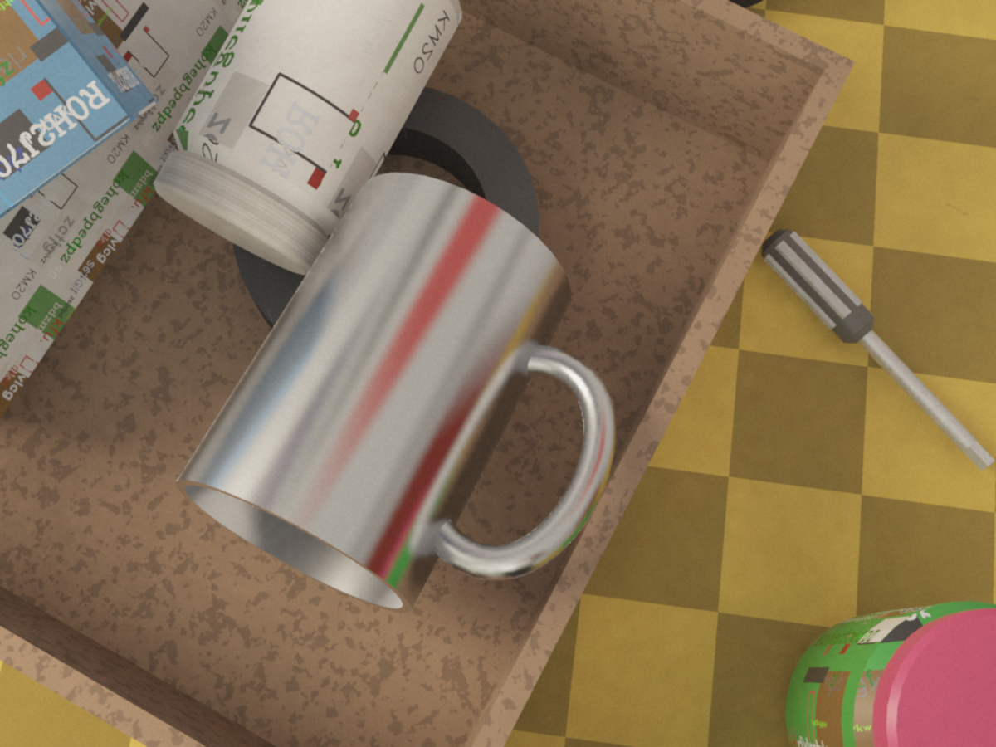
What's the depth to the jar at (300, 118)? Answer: Around 35.1 centimeters.
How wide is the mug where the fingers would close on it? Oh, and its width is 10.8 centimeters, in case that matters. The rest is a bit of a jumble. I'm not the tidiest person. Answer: 10.8 centimeters.
